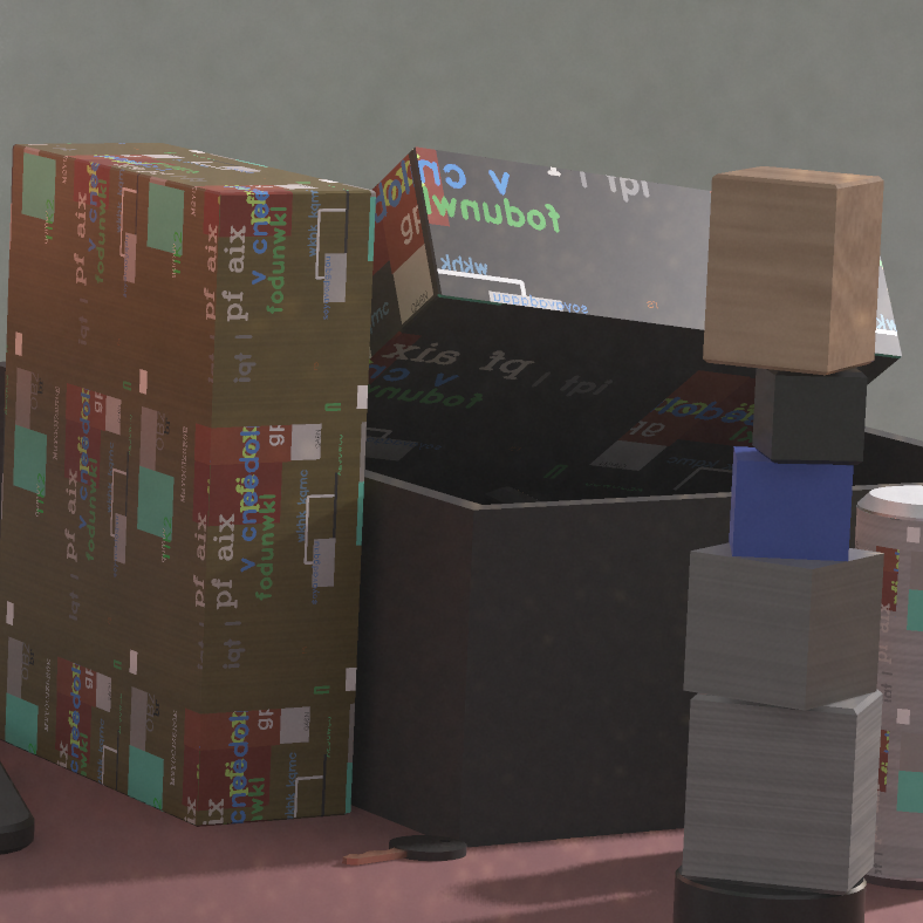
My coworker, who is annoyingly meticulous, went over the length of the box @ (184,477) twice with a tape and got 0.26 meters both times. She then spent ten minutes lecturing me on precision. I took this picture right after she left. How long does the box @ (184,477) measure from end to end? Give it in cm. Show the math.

Physical span ≈ 26.0 cm, as given
So the length is 26.0 cm.
